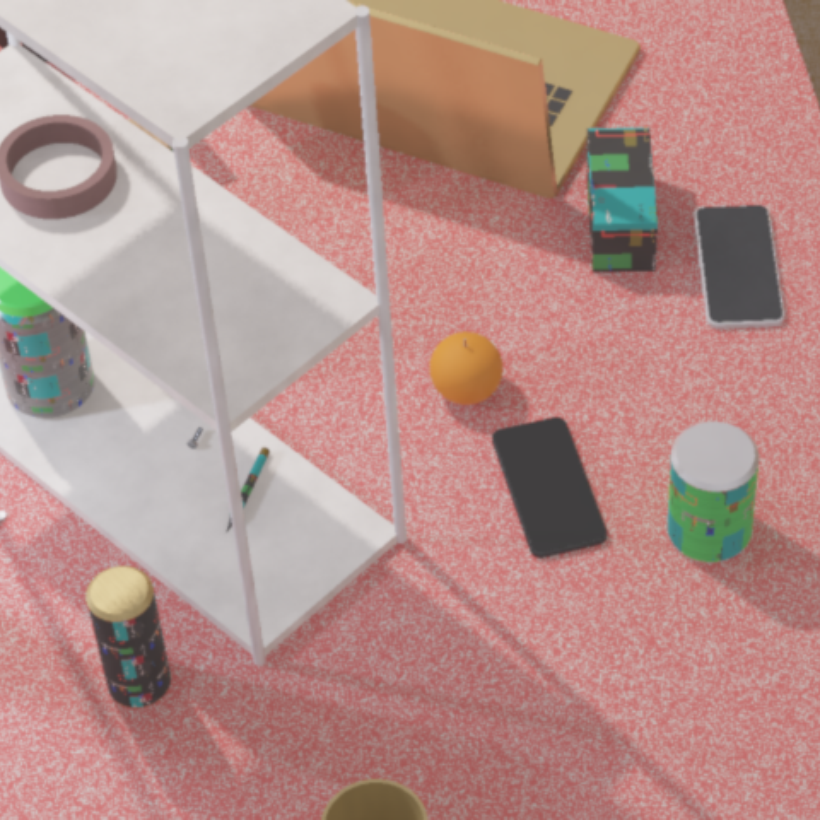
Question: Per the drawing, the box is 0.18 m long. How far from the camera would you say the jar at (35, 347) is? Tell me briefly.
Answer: It's 2.96 m away.

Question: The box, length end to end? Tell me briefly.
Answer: The answer is 0.18 m.

